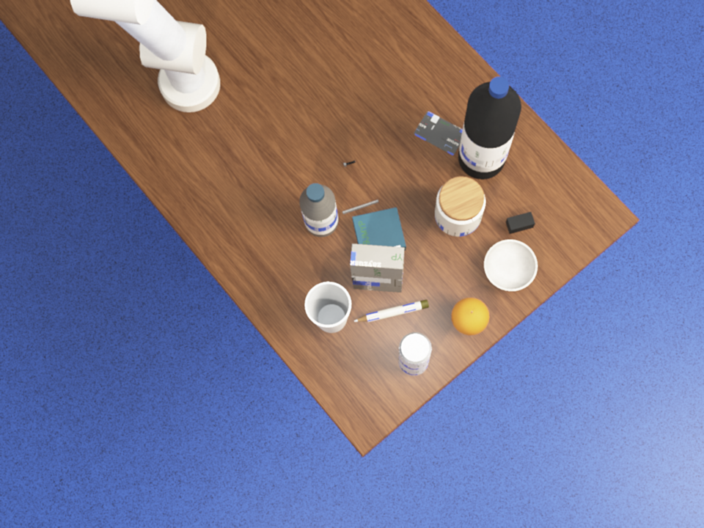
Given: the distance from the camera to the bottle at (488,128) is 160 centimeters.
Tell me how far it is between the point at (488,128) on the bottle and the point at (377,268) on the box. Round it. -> roughly 28 centimeters
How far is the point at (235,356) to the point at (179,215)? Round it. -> roughly 75 centimeters
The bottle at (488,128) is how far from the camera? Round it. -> 160 centimeters
